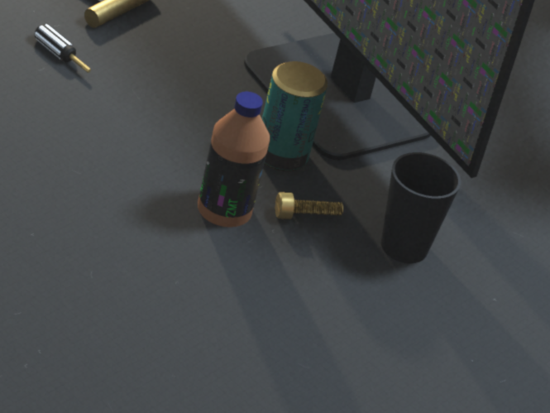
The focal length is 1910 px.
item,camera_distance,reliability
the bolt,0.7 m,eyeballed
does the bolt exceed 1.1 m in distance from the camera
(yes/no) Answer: yes
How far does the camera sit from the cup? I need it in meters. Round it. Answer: 2.1 m, roughly.
